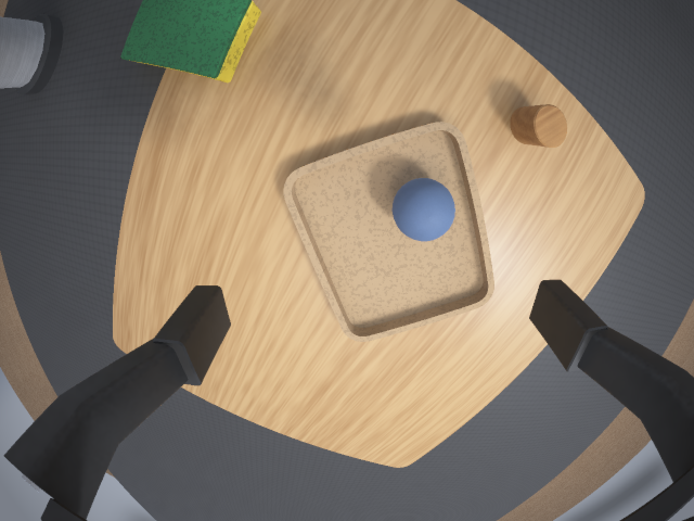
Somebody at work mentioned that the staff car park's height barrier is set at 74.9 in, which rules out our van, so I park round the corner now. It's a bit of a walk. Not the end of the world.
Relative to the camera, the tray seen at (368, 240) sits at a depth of 8.4 in.
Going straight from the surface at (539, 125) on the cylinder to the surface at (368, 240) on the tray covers 5.6 in.
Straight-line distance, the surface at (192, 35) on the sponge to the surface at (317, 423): 14.7 in.
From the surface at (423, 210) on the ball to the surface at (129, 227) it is 9.6 in.
